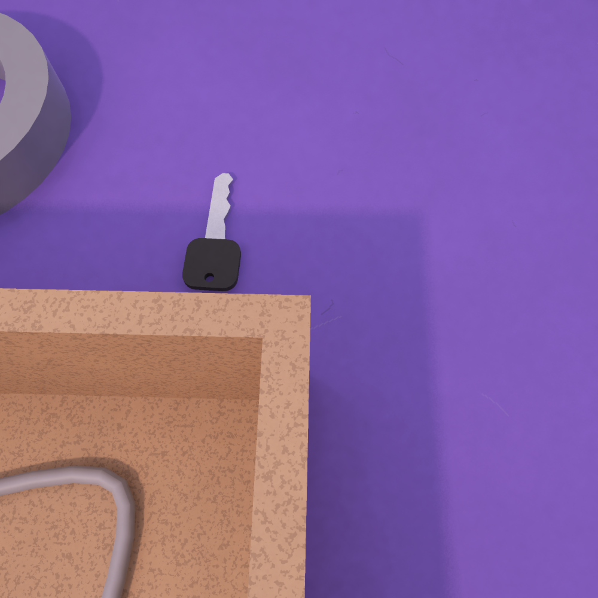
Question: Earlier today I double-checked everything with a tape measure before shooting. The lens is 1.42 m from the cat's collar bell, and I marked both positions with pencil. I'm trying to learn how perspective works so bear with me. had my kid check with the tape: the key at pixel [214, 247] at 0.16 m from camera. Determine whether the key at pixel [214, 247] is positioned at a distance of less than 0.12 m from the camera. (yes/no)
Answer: no

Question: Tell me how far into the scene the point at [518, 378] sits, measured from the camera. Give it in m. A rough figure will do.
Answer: 0.15 m

